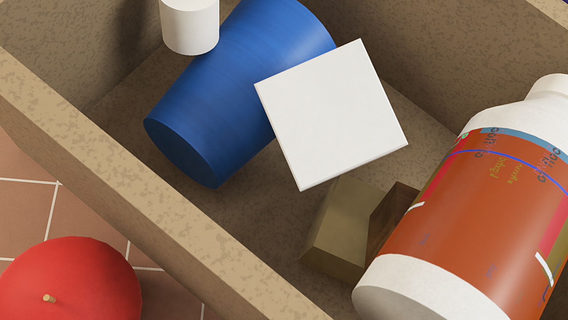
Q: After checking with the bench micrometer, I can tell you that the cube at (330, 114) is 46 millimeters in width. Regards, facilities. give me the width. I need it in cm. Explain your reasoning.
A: Physical size ≈ 4.6 cm (from the question)
There's nothing to calculate: the width is 4.6 cm.
